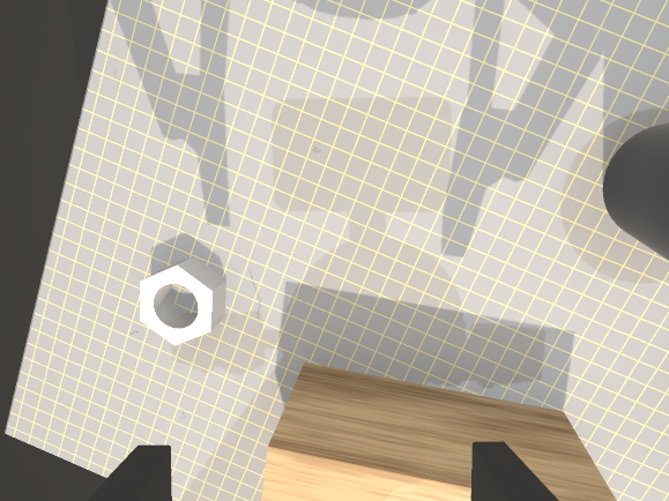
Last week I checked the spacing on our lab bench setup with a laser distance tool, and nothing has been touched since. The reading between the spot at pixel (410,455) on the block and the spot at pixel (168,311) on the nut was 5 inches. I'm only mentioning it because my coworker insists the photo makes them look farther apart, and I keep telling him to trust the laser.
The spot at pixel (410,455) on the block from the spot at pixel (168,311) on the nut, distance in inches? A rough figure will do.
I get 5 inches.
